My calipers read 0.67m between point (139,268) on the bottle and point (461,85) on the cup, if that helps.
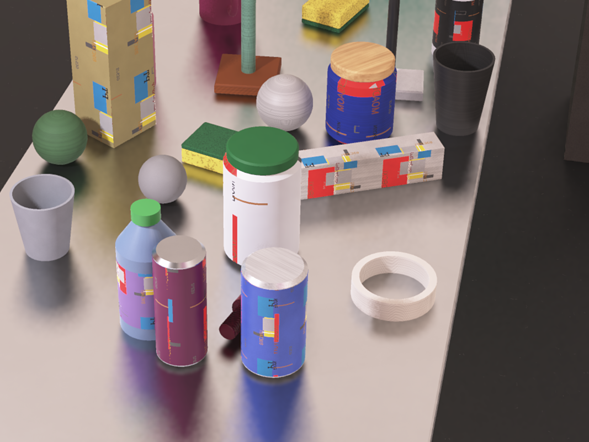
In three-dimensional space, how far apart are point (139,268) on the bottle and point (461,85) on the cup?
0.67m

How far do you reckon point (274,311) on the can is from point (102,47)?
around 0.6m

